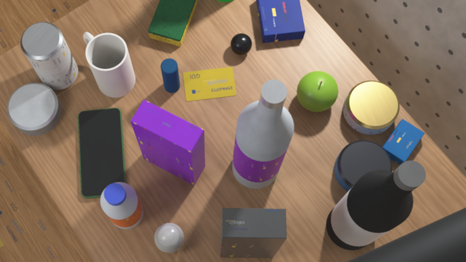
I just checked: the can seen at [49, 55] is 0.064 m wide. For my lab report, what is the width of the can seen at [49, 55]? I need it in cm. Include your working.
Actual span = 6.4 cm, as given
Answer: 6.4 cm
